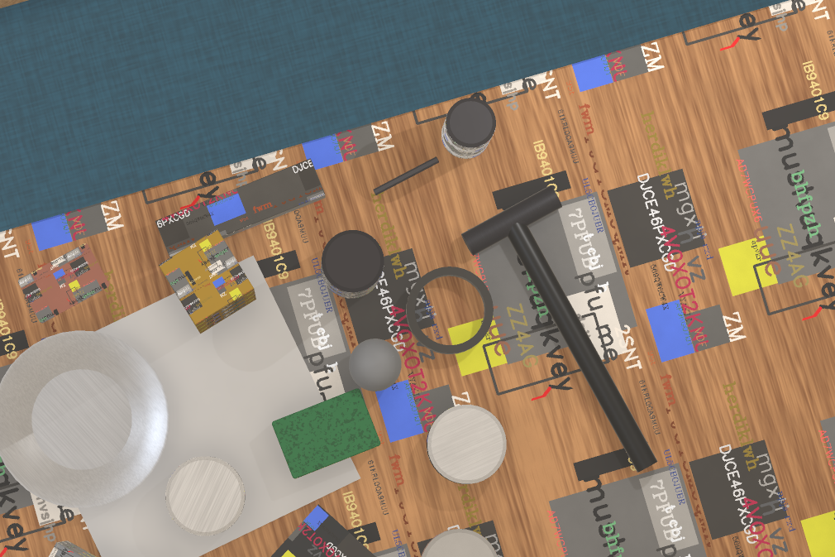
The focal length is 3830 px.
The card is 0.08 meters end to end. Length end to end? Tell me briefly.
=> The overall length of the card works out to 0.08 meters.
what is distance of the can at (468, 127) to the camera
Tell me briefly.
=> The camera is separated from the can at (468, 127) by 3.79 meters.
